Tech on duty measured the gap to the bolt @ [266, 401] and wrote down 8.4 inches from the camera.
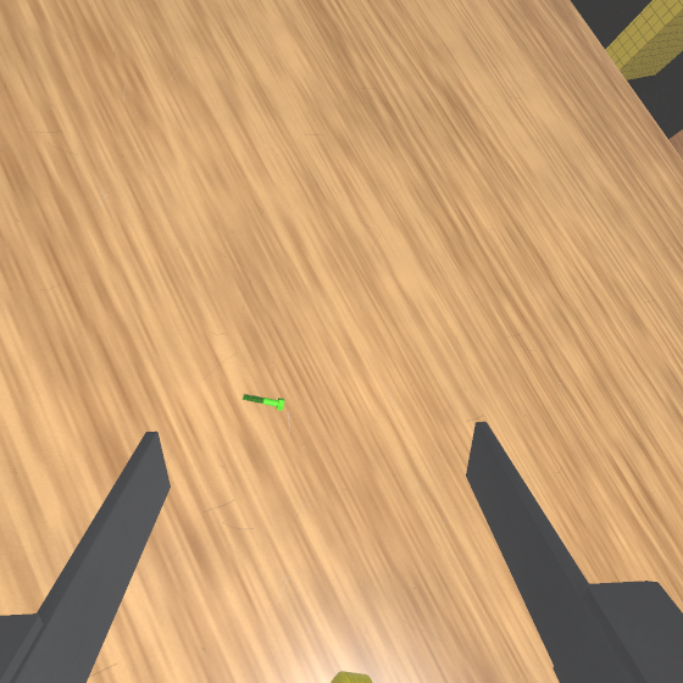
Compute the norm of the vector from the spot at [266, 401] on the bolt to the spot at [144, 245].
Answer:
Taking depth into account, the spot at [266, 401] on the bolt and the spot at [144, 245] are 4.3 inches apart.
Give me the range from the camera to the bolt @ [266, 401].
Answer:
The scene depth at the bolt @ [266, 401] is 8.4 inches.
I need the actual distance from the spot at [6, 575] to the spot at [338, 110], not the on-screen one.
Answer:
A straight line from the spot at [6, 575] to the spot at [338, 110] would be 13 inches long.
